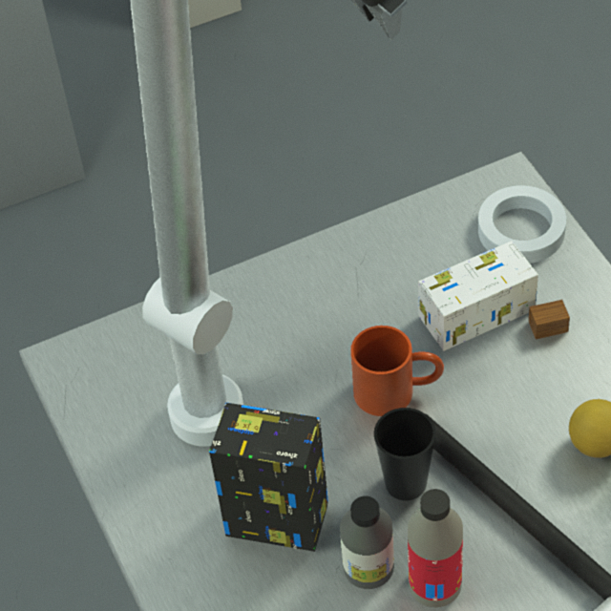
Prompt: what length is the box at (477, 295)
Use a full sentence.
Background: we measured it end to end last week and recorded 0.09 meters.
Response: The true length of the box at (477, 295), not its pixel size, is 0.09 meters.

